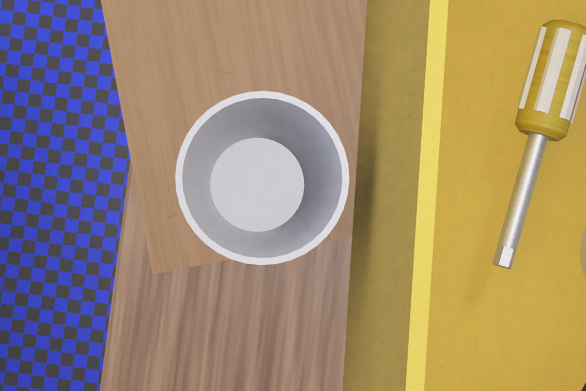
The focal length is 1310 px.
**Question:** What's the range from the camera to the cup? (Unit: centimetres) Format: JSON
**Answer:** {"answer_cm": 66.6}

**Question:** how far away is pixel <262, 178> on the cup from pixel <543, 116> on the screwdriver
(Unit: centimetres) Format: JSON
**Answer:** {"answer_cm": 14.3}

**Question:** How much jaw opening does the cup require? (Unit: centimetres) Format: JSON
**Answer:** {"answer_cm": 7.7}

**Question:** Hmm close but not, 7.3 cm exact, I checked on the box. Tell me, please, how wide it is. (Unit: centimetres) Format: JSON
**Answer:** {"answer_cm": 7.3}

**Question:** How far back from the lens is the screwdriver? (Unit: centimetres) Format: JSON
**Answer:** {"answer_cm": 61.1}

